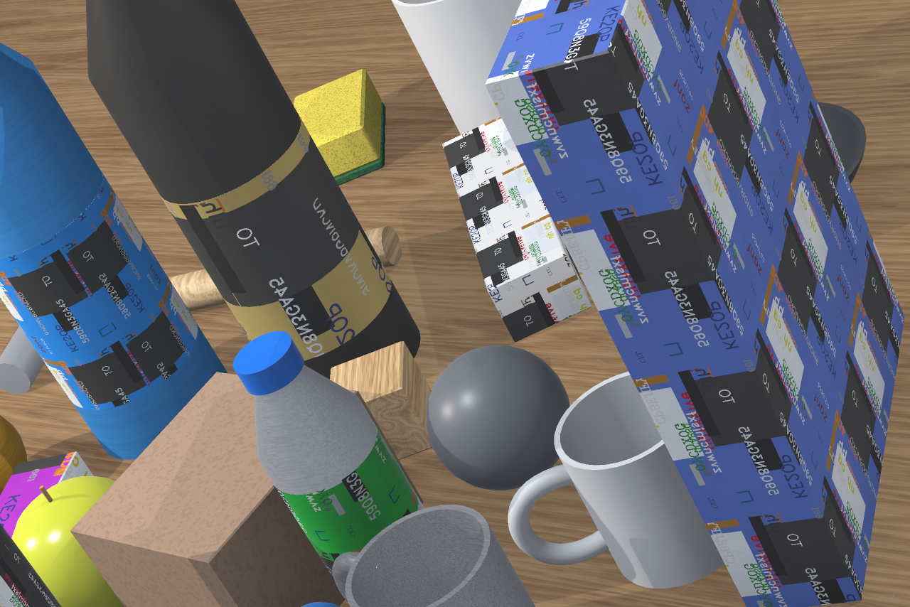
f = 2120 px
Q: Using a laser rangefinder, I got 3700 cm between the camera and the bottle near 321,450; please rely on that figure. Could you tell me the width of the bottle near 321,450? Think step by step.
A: 3700 cm can't be right, so I'll go by the picture.
Distance from the camera ≈ 98.7 cm
Edges: (267, 474), (367, 412)
Apparent size = √((367 - 267)² + (474 - 412)²) = 118 px
True size = distance from the camera · apparent size / focal length = 98.7 · 118 / 2120 = 5.5 cm
